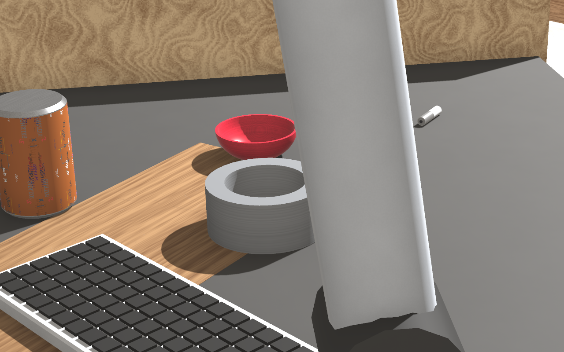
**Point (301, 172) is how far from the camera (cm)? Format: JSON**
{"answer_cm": 109.5}

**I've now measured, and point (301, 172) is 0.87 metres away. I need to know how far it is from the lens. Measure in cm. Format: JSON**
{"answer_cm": 87}

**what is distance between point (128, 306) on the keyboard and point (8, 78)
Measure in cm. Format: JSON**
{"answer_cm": 50.1}

